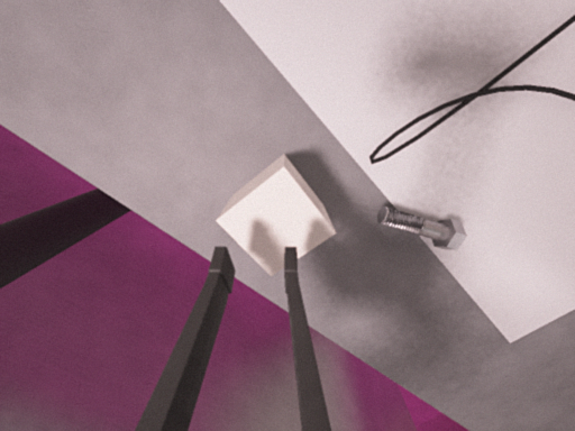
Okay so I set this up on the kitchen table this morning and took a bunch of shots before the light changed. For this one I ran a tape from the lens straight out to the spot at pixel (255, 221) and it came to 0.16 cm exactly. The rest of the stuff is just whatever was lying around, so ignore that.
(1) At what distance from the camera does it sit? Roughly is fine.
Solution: It looks closer to 0.16 meters, so I'd double-check that 0.16 cm.
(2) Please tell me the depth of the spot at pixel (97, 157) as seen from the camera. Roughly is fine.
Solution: approximately 0.2 meters
